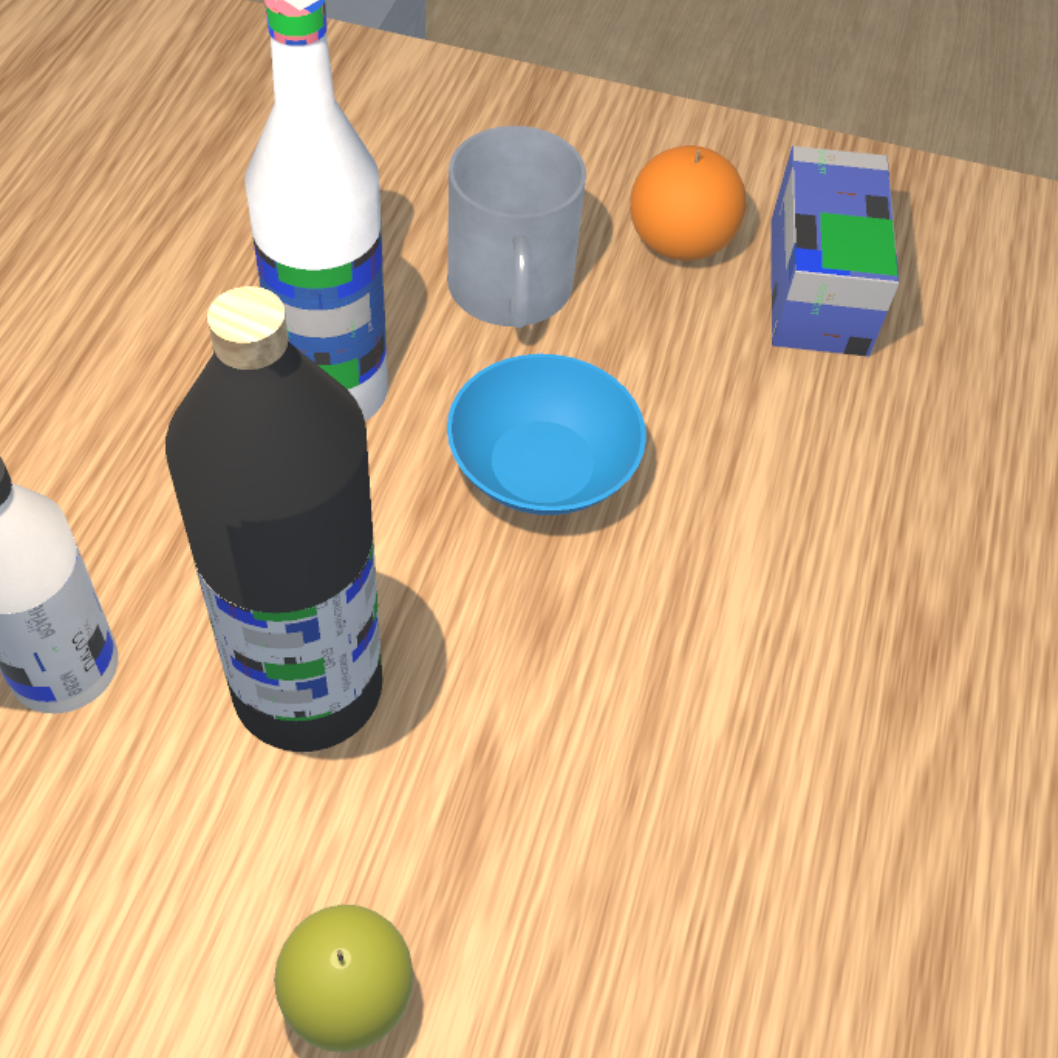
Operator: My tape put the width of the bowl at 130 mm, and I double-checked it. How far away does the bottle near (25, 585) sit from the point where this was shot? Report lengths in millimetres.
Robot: 667
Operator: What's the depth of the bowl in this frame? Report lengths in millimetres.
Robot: 902
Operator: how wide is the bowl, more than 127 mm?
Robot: Yes.
